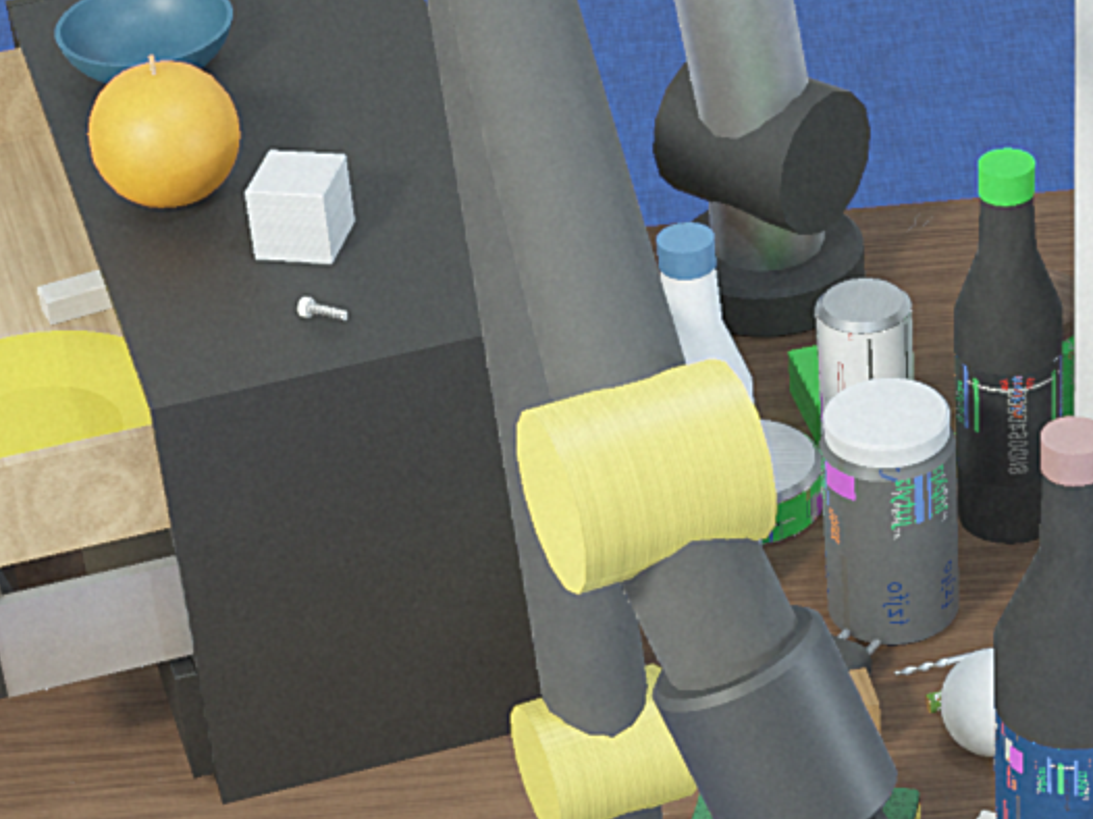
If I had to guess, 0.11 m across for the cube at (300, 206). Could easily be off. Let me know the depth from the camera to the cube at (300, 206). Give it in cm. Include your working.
Actual size ≈ 5.3 cm
Opposite edges: (248, 207), (352, 207)
Size in the image = 352 - 248 = 104 px
Focal length ≈ 3720 px
Depth = focal length · actual size / size in the image = 3720 · 5.3 / 104 = 189.6 cm
